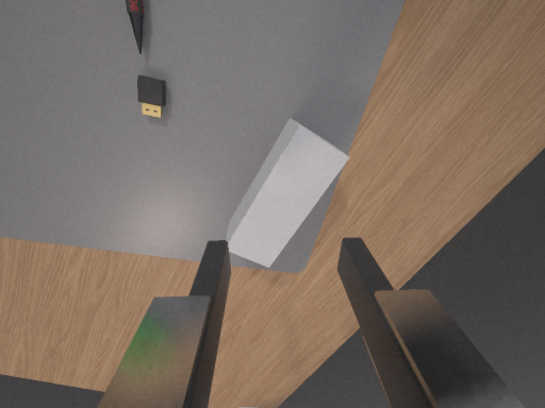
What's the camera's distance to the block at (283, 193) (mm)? 181
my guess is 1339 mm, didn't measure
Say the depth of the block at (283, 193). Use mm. 181
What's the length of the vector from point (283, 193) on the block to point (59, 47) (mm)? 197
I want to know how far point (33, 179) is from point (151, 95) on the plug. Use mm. 142
